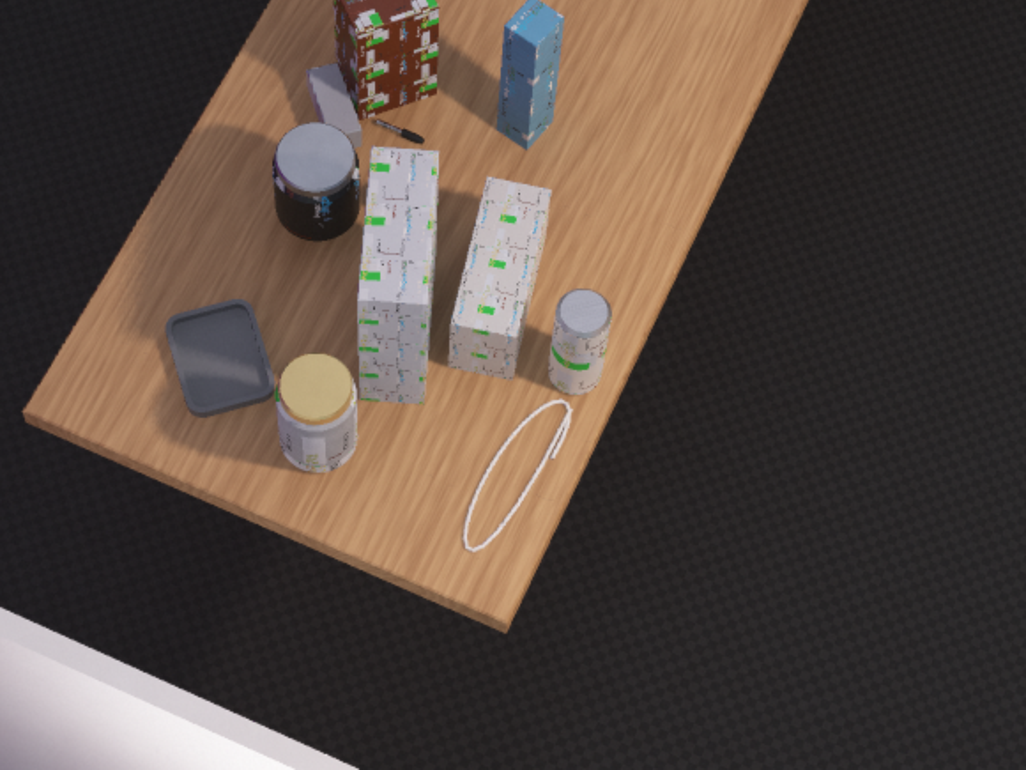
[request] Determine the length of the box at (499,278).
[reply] 0.19 m.
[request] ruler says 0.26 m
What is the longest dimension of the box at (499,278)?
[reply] 0.26 m.
